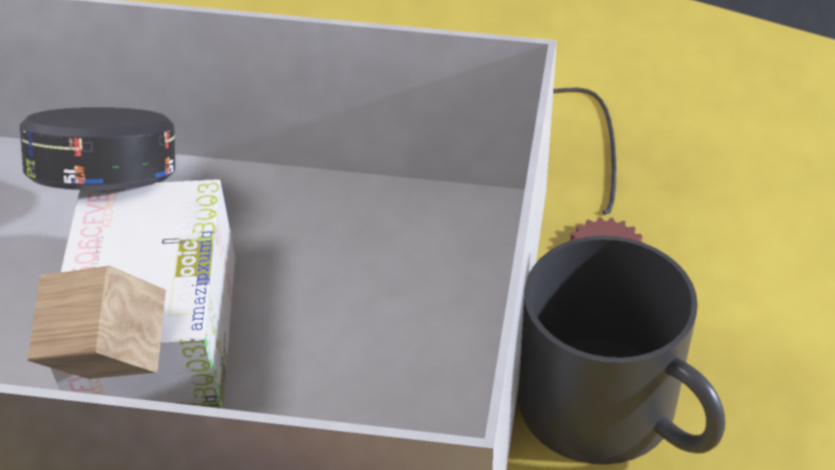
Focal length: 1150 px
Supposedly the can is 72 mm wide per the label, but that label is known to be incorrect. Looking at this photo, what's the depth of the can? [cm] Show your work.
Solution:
Real size: about 8.2 cm
Edge pixels: (21, 148), (174, 148)
Size in pixels = 174 - 21 = 153 px
Distance = focal length * real size / size in pixels = 1150 * 8.2 / 153 = 61.6 cm
